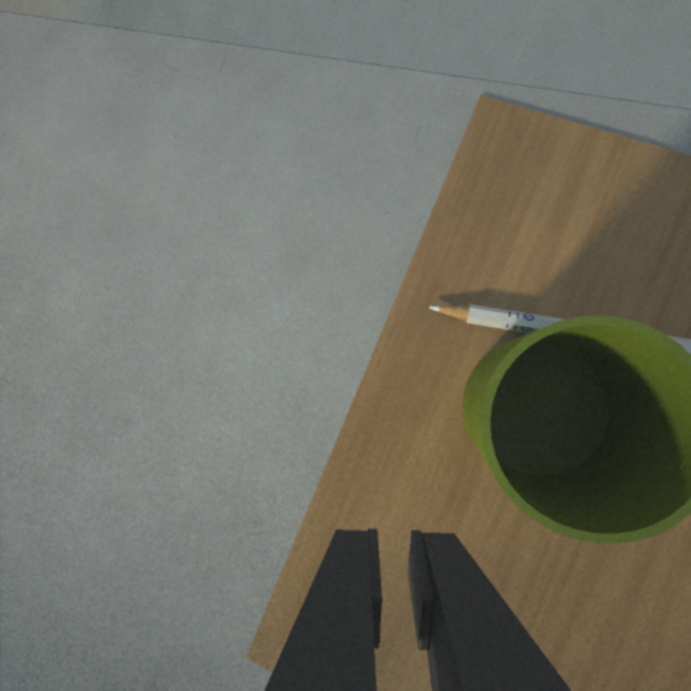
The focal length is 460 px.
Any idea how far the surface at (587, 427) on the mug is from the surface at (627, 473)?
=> Approximately 1.7in.
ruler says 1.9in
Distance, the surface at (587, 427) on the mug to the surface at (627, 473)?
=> 1.9in.
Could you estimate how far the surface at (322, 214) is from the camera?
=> Approximately 11.3in.
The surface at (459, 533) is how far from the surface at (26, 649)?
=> Approximately 11.6in.
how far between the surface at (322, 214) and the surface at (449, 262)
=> Approximately 3.3in.
